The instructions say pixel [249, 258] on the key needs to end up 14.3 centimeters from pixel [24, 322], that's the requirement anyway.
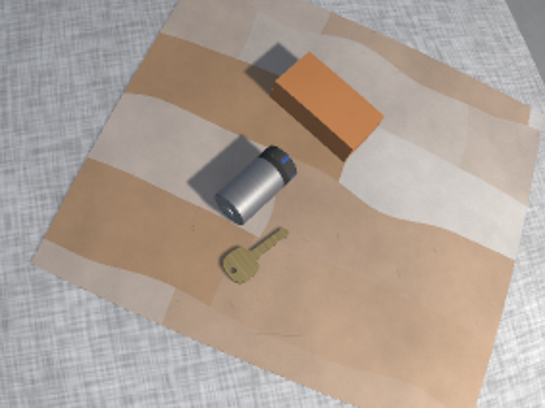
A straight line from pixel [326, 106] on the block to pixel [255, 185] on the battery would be 7.9 centimeters long.
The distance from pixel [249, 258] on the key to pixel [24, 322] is 14.7 centimeters.
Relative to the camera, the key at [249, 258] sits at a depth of 38.2 centimeters.
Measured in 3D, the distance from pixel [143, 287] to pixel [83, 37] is 19.1 centimeters.
